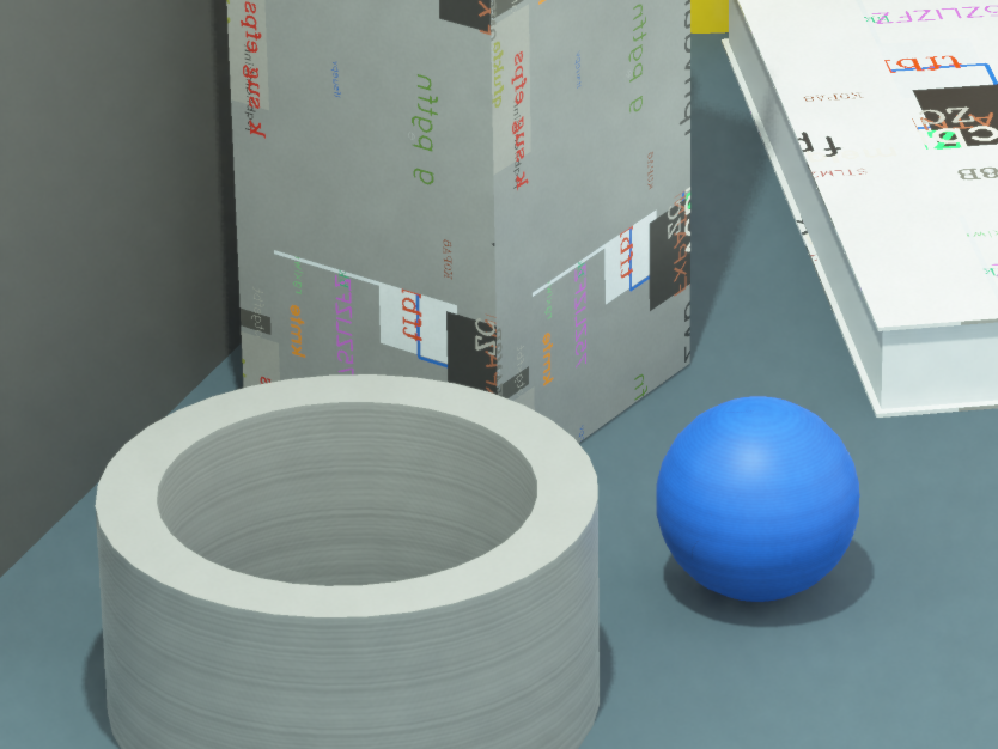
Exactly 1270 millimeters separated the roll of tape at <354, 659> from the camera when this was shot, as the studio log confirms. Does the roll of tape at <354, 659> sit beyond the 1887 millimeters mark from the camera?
no
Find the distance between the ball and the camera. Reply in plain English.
1355 millimeters.
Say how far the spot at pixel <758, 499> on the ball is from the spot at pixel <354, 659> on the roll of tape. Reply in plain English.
I get 132 millimeters.
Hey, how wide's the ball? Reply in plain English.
51 millimeters
